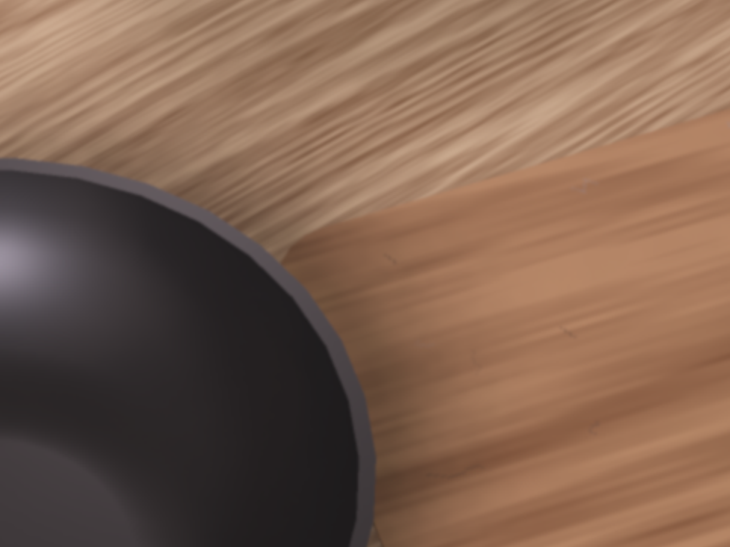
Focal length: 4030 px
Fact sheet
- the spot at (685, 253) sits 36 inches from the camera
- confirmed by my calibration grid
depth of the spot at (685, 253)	36 inches.
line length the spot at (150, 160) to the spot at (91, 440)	3.3 inches.
